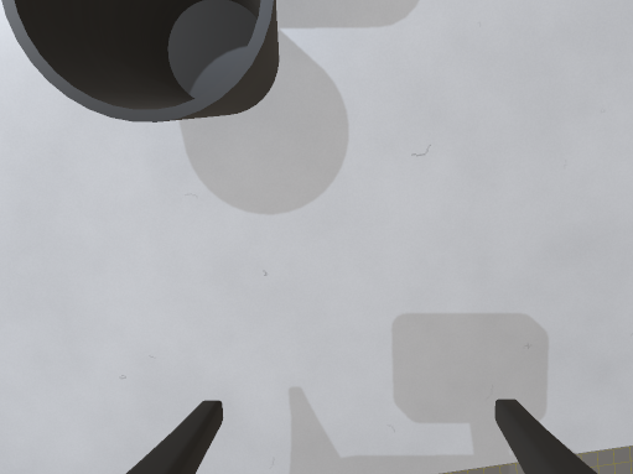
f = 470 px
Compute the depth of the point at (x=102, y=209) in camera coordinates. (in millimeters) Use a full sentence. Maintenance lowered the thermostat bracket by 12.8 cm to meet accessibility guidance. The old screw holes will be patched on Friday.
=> Measured from the camera, the point at (x=102, y=209) is 206 millimetres away.
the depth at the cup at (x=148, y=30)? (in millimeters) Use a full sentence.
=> The range from the camera to the cup at (x=148, y=30) is 176 millimetres.
